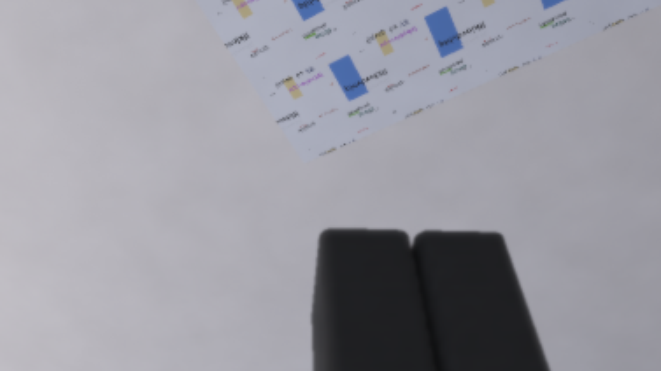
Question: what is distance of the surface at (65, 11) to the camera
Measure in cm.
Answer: 30.6

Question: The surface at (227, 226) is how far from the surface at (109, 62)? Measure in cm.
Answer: 13.2

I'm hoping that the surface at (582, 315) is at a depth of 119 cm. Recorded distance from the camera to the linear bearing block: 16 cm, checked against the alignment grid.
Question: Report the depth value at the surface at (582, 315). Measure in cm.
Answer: 48.4

